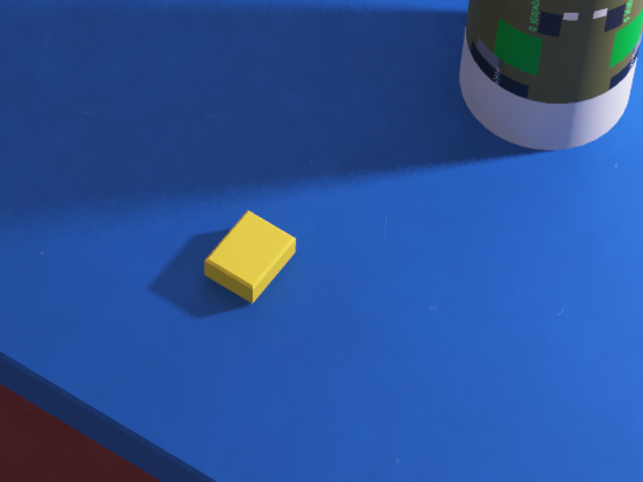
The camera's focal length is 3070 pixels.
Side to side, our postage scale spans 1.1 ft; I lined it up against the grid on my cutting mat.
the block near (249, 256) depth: 5 ft
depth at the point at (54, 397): 4.9 ft
